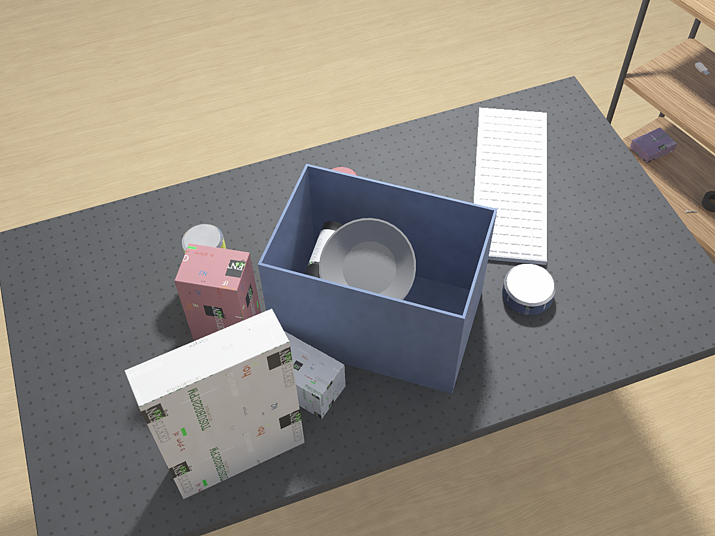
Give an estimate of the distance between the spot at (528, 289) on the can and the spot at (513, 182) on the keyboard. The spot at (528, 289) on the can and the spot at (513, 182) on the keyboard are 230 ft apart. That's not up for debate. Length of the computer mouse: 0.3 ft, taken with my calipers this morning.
230 ft can't be right. It looks like about 0.8 ft.

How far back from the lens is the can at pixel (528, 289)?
roughly 4.7 ft

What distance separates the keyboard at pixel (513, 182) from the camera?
roughly 5.2 ft

